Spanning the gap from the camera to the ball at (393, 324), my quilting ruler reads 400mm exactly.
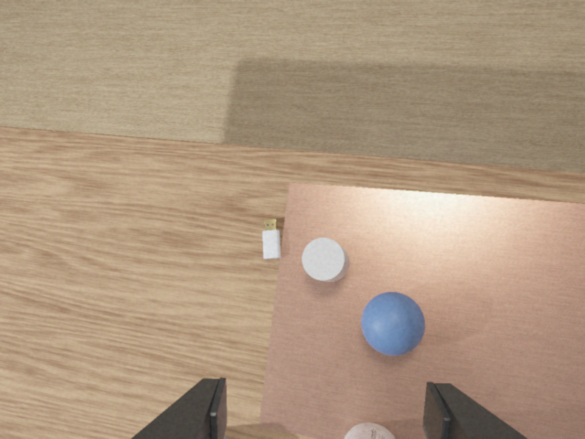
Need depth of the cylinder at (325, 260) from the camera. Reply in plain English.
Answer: Depth: 431mm.
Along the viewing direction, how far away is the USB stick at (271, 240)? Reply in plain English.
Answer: The camera is 487mm from the USB stick at (271, 240).
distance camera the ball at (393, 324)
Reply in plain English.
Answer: It's 400mm away.
